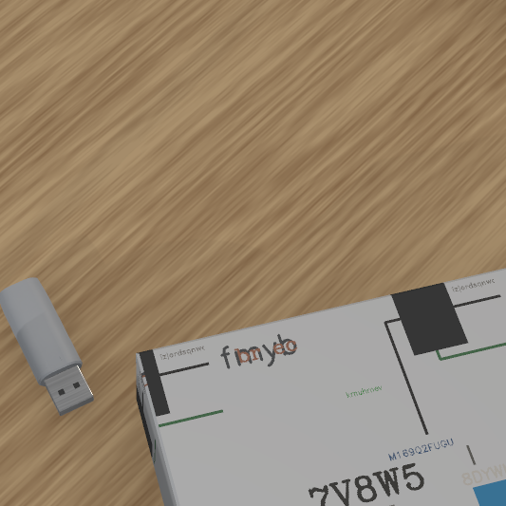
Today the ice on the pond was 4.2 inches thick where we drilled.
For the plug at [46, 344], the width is 0.6 inches.
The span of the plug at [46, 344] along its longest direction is 1.8 inches.
